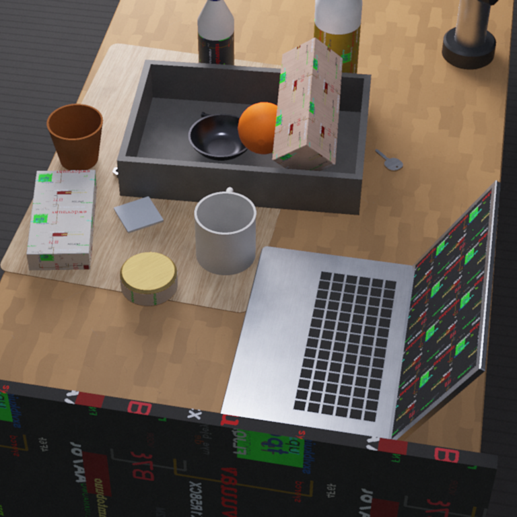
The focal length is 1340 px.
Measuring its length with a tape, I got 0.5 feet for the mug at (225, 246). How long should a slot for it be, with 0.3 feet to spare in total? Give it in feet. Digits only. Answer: 0.8
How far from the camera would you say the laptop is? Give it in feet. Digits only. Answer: 7.6
